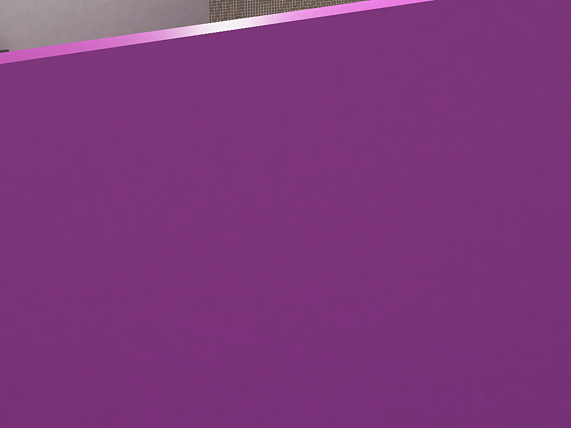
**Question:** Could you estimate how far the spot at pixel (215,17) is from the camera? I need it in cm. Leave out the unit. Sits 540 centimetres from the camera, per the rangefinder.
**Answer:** 540

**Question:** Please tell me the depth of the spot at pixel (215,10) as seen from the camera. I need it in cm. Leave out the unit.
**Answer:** 538.5

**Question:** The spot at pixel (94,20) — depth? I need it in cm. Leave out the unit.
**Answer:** 153.7

